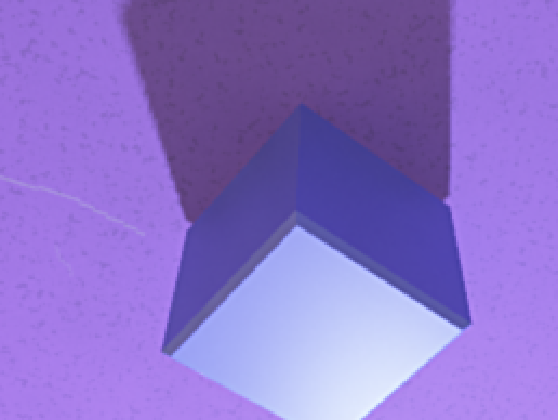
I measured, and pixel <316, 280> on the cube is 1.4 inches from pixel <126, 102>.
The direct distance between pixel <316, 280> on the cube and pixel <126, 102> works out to 1.4 inches.
